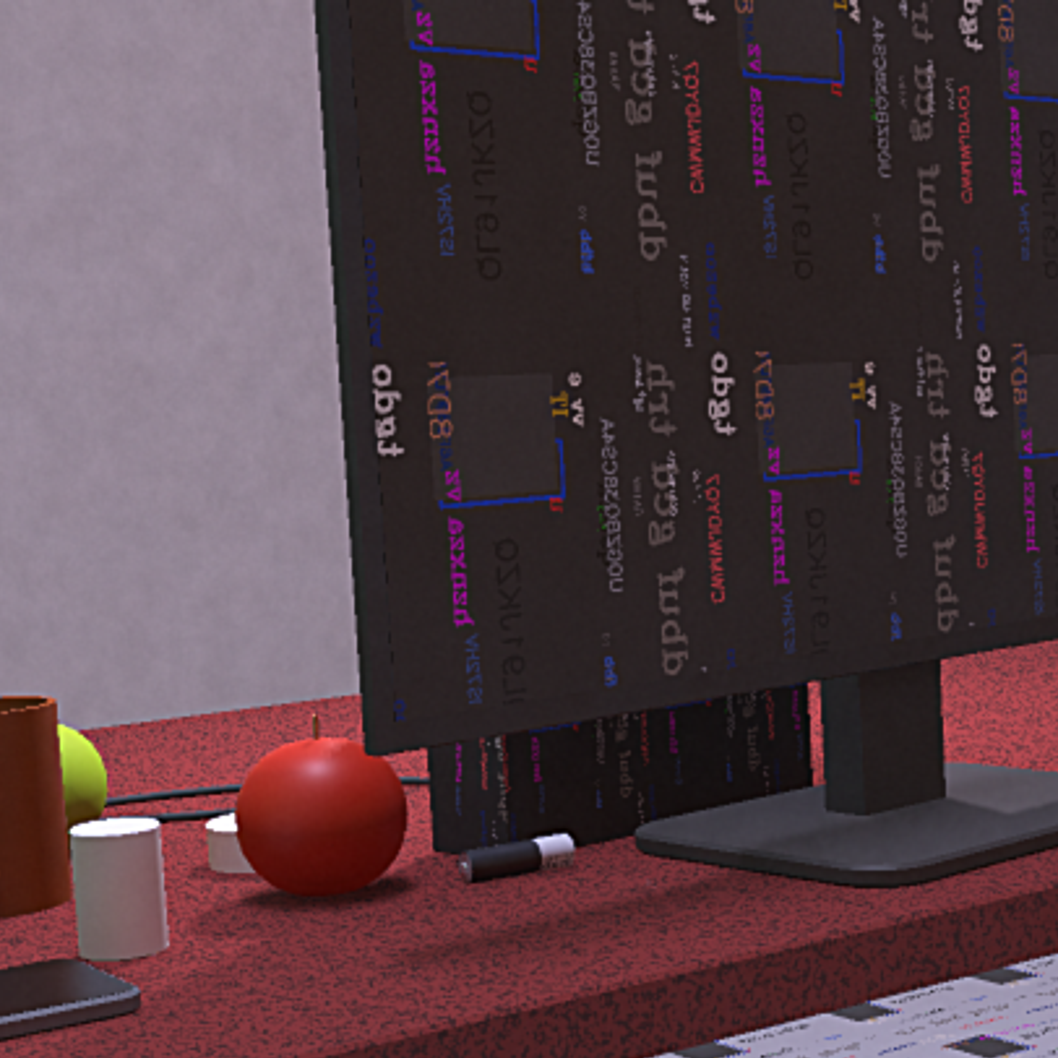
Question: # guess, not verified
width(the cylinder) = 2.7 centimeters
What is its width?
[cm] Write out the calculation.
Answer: Depth ~ 90.1 cm
Edge pixels: (77, 893), (162, 886)
Size in the image = sqrt((162 - 77)**2 + (893 - 886)**2) = 85 px
Focal length ~ 2380 px
True size = depth * size in the image / focal length = 90.1 * 85 / 2380 = 3.2 cm
